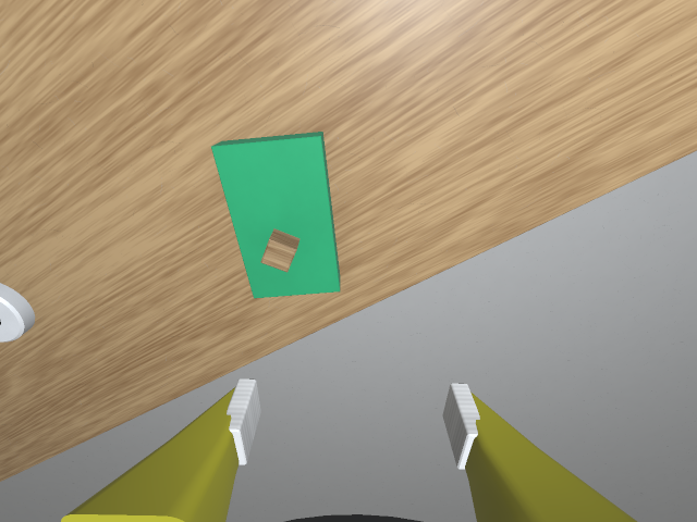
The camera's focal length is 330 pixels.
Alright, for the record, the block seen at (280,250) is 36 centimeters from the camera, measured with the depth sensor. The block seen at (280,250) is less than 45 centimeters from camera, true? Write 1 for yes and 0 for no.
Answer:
1
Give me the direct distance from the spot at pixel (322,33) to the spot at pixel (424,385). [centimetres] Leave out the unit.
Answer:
169
